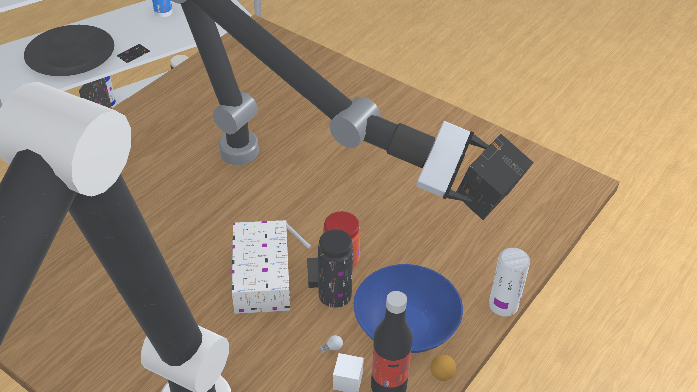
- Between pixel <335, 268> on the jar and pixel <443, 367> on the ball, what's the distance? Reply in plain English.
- They're about 0.24 metres apart.
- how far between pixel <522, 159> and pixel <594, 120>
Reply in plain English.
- Looks like 1.62 metres.
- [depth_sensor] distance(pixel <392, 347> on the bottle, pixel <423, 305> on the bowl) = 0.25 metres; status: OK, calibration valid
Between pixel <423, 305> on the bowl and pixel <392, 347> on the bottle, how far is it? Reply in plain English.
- That's given as 0.25 metres.
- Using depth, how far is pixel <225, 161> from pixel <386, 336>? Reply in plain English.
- It comes to 0.67 metres.
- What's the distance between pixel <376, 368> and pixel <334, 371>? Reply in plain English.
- Straight line: 0.08 metres.
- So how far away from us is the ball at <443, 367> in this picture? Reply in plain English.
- The depth is 1.43 metres.
